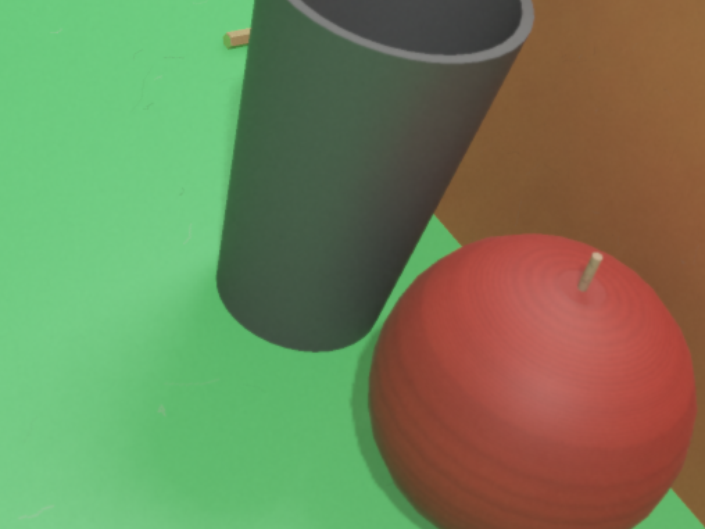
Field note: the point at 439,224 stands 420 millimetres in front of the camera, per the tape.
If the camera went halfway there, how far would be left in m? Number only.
0.21

